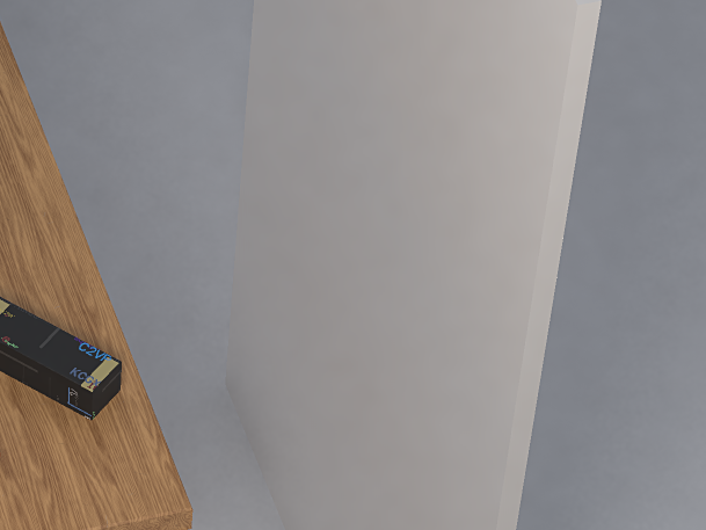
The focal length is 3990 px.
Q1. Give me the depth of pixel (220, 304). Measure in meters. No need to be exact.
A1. approximately 4.6 meters

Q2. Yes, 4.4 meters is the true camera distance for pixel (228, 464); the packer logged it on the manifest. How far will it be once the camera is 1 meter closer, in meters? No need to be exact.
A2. 3.4 meters

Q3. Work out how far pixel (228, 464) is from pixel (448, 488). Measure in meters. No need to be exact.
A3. approximately 0.7 meters

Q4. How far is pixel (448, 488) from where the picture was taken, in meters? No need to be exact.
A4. approximately 3.7 meters

